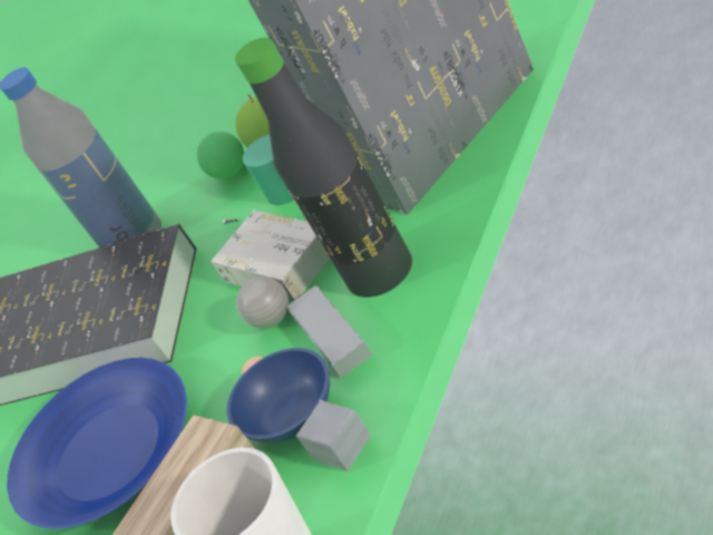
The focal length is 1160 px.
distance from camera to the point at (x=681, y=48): 202cm.
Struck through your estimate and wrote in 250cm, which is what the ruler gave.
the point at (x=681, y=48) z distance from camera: 250cm.
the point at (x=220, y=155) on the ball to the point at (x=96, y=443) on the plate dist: 39cm.
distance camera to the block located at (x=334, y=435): 100cm.
